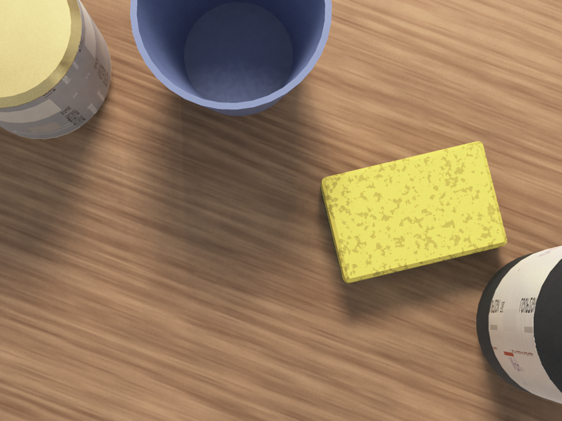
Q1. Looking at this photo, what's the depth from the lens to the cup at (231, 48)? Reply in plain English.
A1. The camera sees the cup at (231, 48) at a depth of 670mm.

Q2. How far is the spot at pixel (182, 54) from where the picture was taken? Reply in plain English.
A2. The distance between the lens and the spot at pixel (182, 54) is 665mm.

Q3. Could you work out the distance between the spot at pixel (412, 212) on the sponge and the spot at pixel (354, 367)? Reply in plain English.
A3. As the crow flies, the spot at pixel (412, 212) on the sponge to the spot at pixel (354, 367) is 89mm.

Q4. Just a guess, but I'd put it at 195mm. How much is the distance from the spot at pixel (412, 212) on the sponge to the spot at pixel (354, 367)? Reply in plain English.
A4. Measured point to point, the spot at pixel (412, 212) on the sponge and the spot at pixel (354, 367) are 89mm apart.

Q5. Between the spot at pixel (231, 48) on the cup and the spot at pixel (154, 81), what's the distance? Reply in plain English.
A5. Taking depth into account, the spot at pixel (231, 48) on the cup and the spot at pixel (154, 81) are 45mm apart.

